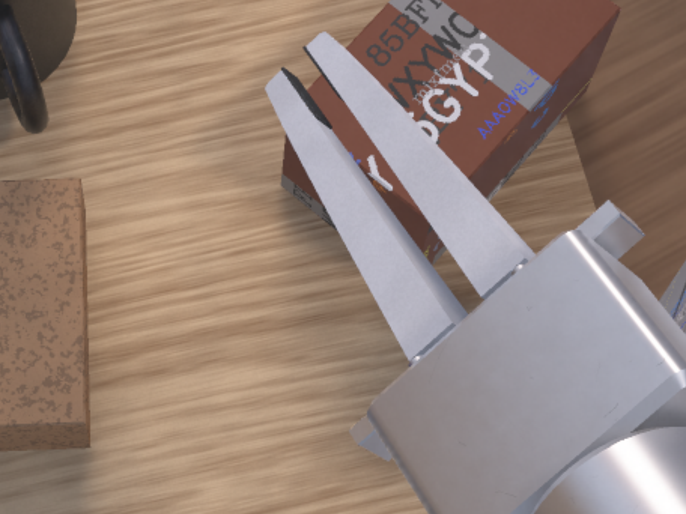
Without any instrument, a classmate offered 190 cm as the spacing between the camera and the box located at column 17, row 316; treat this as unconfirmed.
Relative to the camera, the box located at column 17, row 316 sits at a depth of 78 cm.
